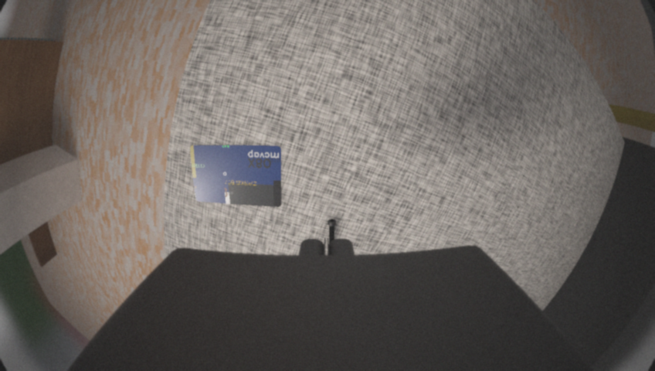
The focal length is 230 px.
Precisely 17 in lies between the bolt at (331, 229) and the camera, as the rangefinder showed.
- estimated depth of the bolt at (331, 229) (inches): 17
